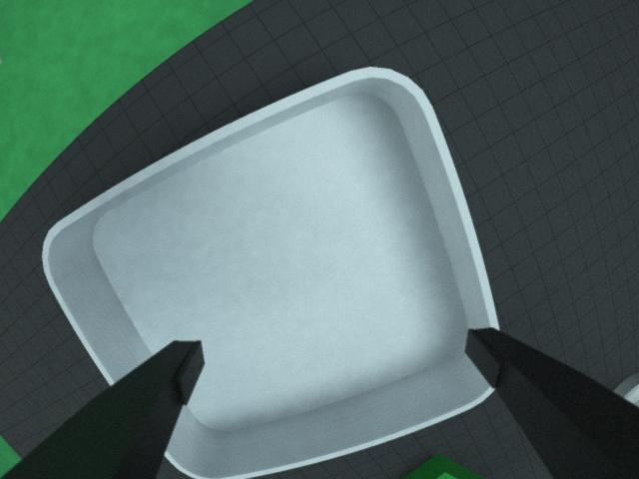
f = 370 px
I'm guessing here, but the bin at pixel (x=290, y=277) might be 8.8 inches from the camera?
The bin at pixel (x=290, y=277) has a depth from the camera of 9.8 inches.
